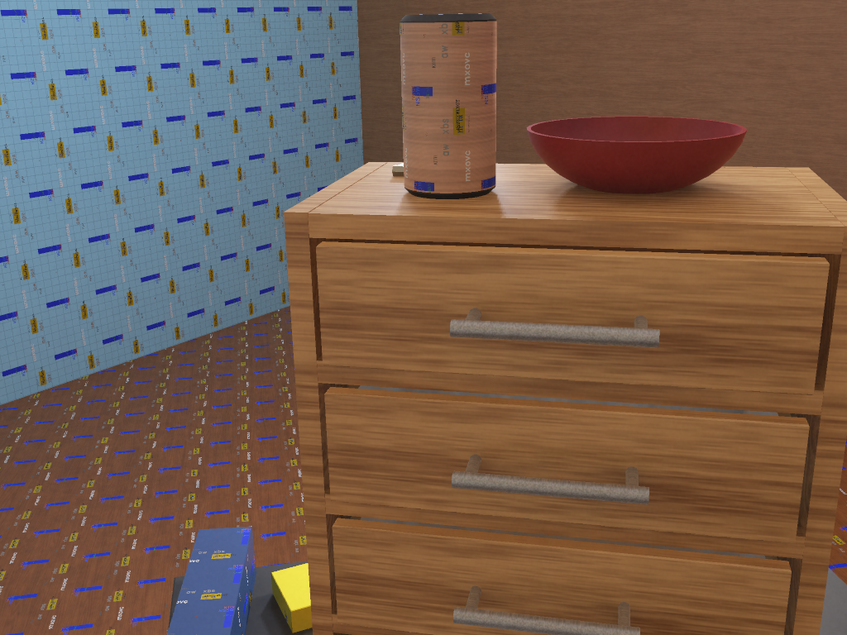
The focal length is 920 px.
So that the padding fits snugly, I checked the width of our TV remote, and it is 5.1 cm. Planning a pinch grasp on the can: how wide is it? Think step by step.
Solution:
Distance from the camera: about 62.8 cm
Opposite edges: (402, 107), (495, 105)
Size in the image = sqrt((495 - 402)^2 + (107 - 105)^2) = 93 px
Real size = distance from the camera * size in the image / focal length = 62.8 * 93 / 920 = 6.3 cm
